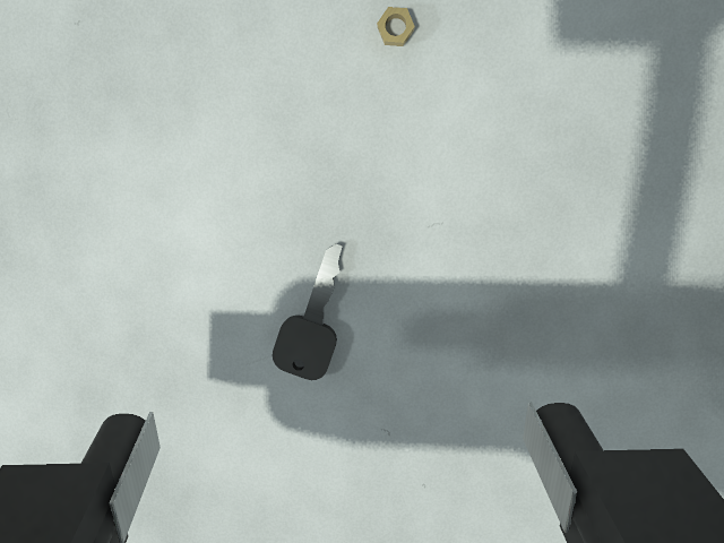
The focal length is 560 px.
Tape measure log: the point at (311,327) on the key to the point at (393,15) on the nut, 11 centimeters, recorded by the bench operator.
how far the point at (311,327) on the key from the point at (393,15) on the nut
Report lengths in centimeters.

11 centimeters

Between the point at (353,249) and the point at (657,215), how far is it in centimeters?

about 10.4 centimeters

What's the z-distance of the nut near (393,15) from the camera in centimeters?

about 18.6 centimeters

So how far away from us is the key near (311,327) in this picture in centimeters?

about 20.5 centimeters

